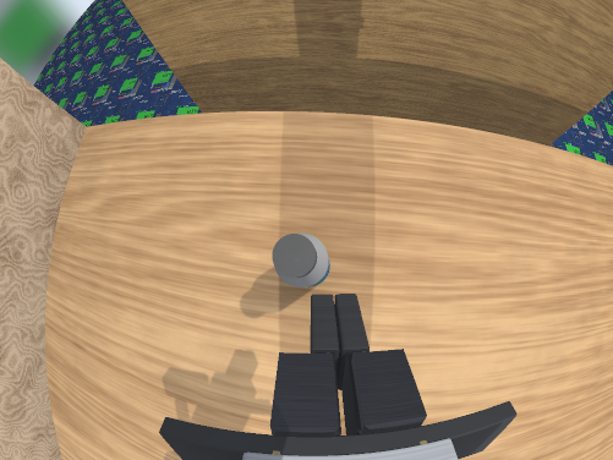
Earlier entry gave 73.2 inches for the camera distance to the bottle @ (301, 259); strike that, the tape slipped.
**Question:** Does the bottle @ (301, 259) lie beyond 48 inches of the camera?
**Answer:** No

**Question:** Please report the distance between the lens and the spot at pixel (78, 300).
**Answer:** Around 12.7 inches

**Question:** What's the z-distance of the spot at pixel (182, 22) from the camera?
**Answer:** Around 18.2 inches

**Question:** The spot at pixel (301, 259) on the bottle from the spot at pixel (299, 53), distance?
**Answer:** Around 23.5 inches

